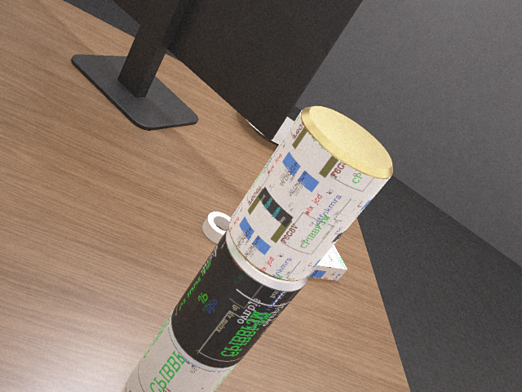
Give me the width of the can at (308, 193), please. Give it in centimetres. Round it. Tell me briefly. 7 cm or so.
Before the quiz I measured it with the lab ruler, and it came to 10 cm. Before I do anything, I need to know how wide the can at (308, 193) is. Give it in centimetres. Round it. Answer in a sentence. The answer is 10 cm.
